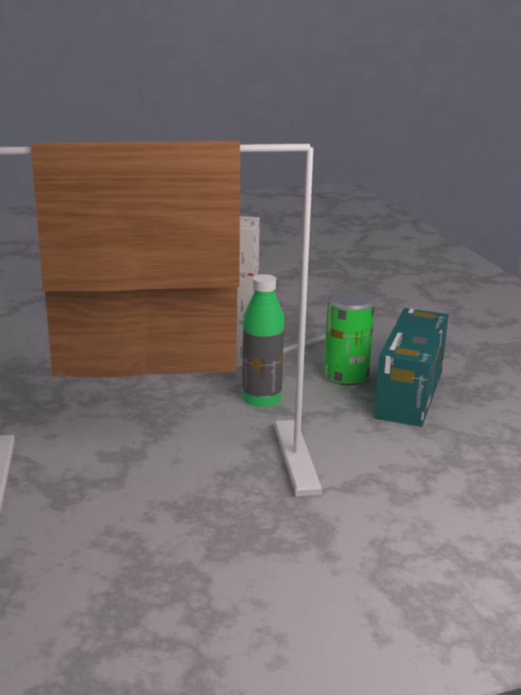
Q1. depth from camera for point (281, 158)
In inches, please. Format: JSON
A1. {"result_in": 144.5}

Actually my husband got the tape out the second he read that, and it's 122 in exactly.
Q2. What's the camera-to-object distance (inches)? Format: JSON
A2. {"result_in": 122}

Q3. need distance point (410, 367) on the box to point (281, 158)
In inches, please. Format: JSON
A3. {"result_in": 87.6}

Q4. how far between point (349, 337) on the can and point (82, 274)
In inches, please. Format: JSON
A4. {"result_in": 14.4}

